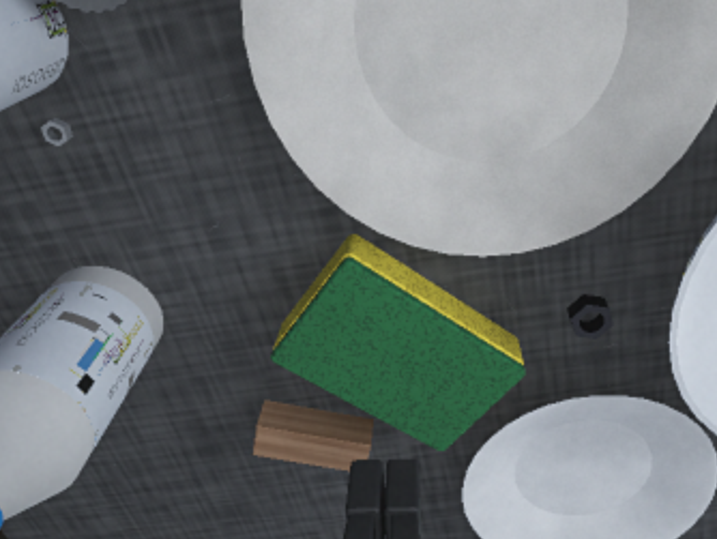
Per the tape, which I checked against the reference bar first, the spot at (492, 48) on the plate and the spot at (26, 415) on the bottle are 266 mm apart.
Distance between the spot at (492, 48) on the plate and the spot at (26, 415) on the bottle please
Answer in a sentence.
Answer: Measured in 3D, the distance from the spot at (492, 48) on the plate to the spot at (26, 415) on the bottle is 266 mm.
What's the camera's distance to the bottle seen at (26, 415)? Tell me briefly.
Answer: The bottle seen at (26, 415) sits 285 mm from the camera.
